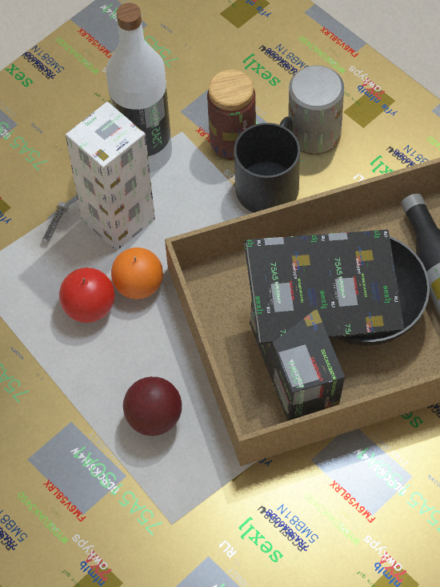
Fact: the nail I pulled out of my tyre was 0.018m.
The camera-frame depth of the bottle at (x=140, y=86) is 2.1m.
